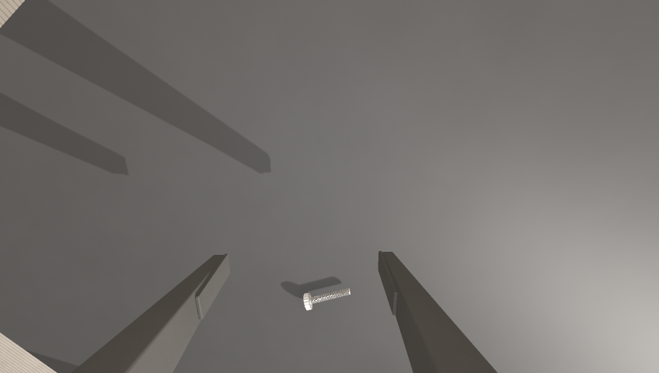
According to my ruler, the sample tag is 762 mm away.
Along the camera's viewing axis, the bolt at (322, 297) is 233 mm out.
